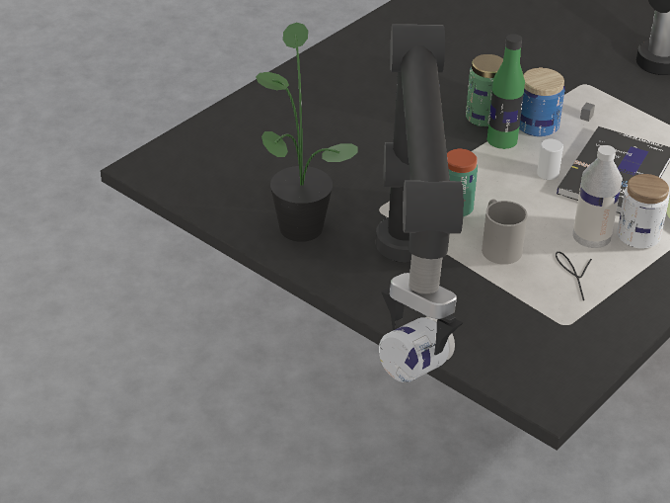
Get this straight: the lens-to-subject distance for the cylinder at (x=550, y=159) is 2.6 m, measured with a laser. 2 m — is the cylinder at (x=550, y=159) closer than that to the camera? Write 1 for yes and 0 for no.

0

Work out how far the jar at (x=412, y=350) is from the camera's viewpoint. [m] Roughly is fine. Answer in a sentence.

That's 2.1 m.

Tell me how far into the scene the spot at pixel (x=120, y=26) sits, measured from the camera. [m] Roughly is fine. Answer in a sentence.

That's 4.6 m.

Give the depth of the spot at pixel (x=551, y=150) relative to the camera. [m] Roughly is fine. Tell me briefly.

2.6 m.

